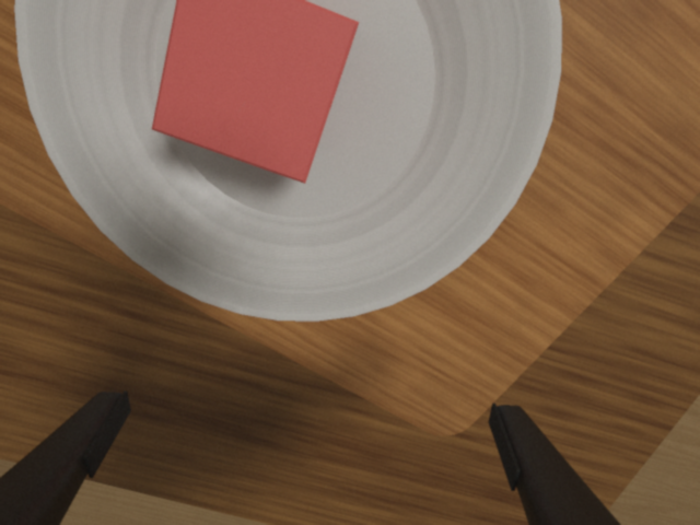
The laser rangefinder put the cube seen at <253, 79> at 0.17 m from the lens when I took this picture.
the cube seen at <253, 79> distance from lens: 0.17 m
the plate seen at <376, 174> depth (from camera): 0.242 m
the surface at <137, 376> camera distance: 0.299 m
